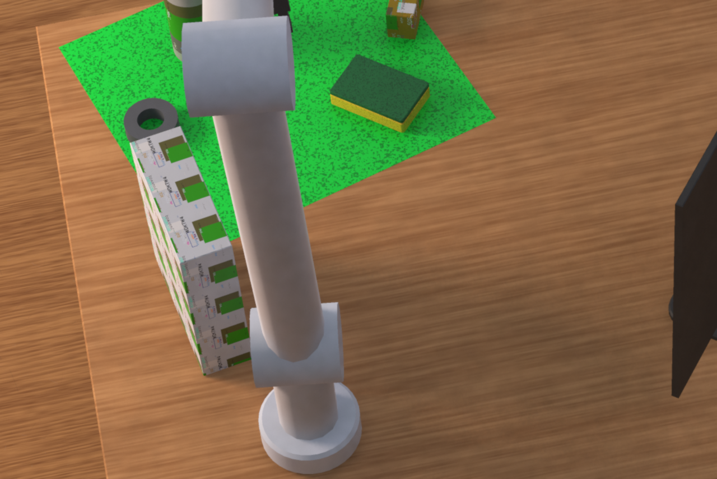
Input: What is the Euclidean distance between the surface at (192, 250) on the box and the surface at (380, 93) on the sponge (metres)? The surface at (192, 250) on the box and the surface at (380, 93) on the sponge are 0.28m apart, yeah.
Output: 0.28m
